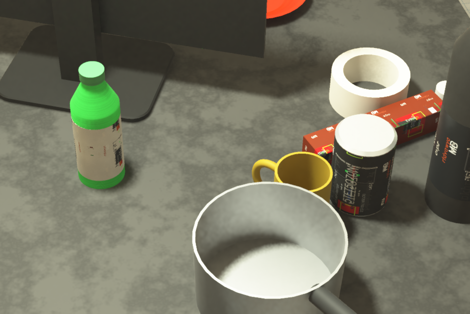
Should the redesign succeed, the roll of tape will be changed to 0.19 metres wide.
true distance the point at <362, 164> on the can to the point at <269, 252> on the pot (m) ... 0.15
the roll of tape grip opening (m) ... 0.11
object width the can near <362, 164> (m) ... 0.07
